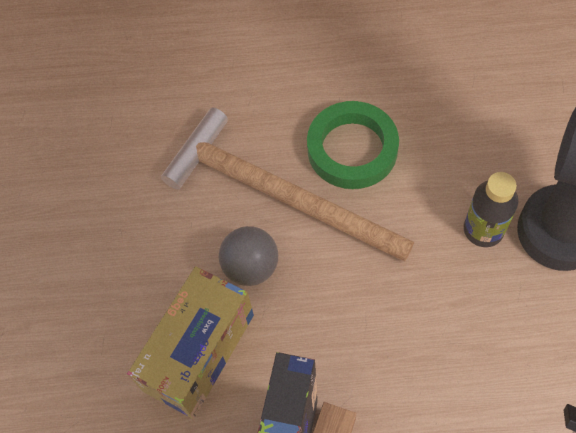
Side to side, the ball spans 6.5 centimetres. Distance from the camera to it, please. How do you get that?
Actual size = 6.5 cm (your figure)
Edges: (218, 256), (278, 256)
Apparent size = 278 - 218 = 60 px
Focal length ≈ 780 px
Depth = focal length * actual size / apparent size = 780 * 6.5 / 60 = 84.5 cm
